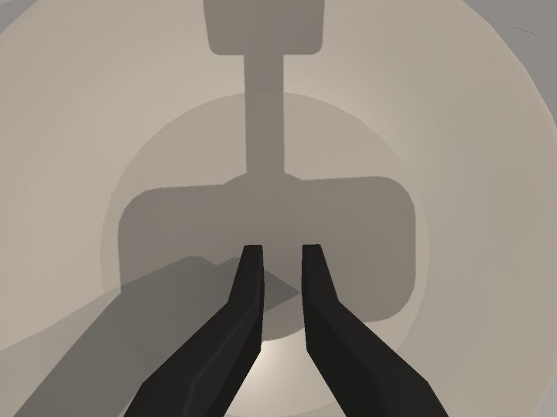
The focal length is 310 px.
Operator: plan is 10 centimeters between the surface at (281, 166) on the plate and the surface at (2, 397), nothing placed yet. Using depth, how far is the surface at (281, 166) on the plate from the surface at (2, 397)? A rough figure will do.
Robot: Around 13 centimeters
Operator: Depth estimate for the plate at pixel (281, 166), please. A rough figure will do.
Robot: Around 12 centimeters
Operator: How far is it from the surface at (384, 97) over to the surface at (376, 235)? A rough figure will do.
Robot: Around 6 centimeters
